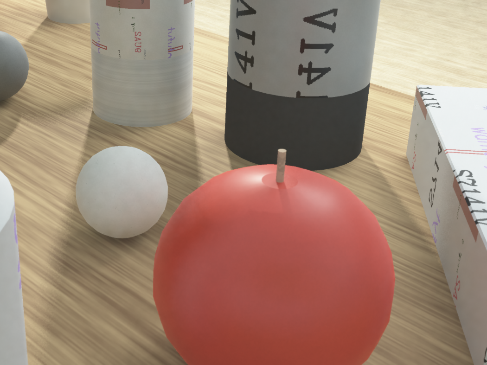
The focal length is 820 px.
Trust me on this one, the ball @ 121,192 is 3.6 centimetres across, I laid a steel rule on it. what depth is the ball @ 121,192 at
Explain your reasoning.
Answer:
Actual size ≈ 3.6 cm (your figure)
Edges: (89, 224), (154, 159)
Size in the image = √((154 - 89)² + (224 - 159)²) = 92 px
Distance = focal length · actual size / size in the image = 820 · 3.6 / 92 = 32.1 cm
